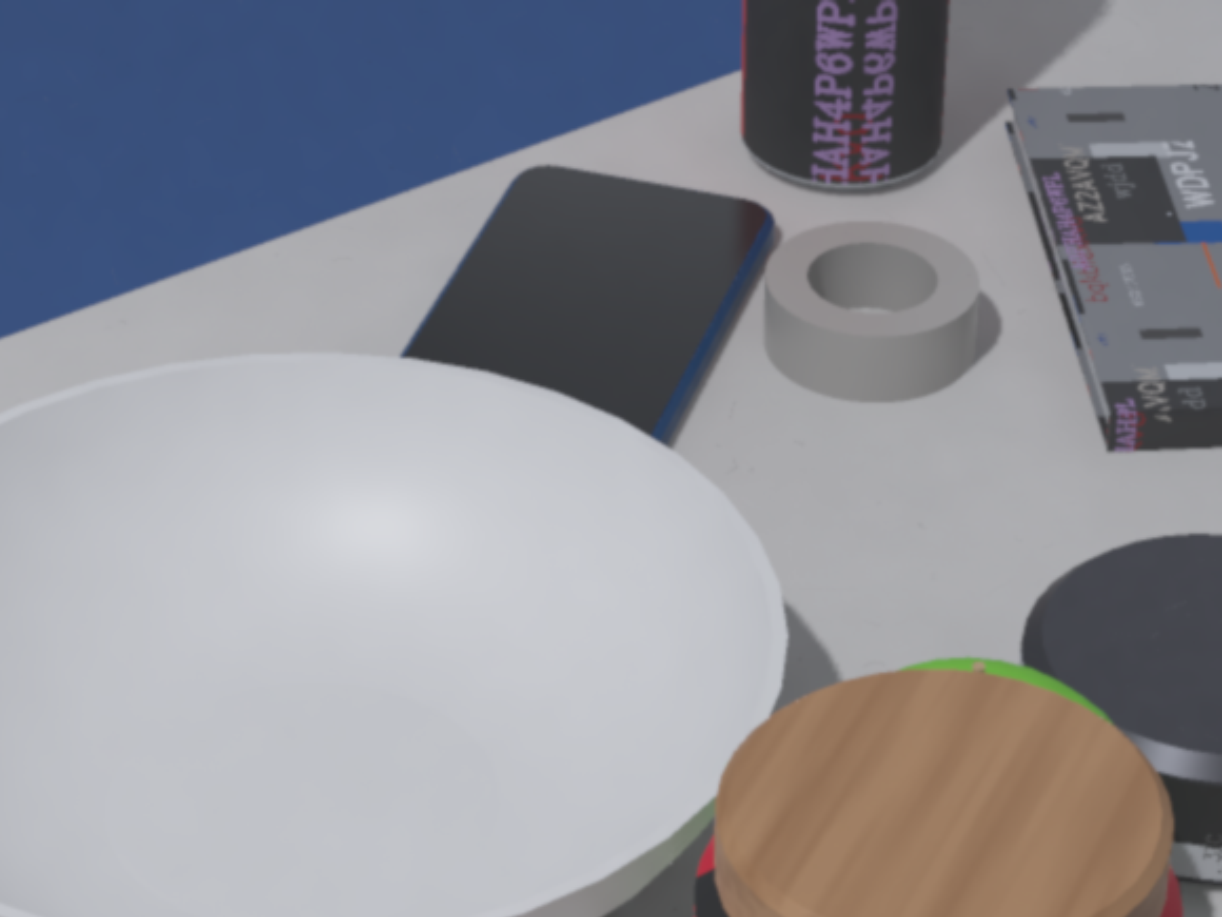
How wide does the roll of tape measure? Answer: 0.051 m
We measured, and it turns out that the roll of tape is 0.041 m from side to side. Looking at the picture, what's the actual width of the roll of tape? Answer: 0.041 m
